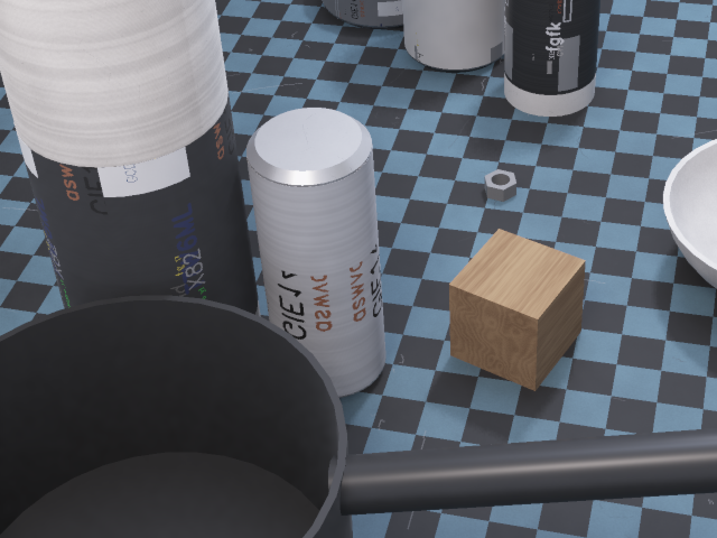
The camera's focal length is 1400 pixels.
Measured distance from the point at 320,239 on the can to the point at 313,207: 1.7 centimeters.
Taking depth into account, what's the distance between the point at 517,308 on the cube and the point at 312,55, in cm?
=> about 30.6 centimeters
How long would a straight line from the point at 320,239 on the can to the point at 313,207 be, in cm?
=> 1.7 centimeters
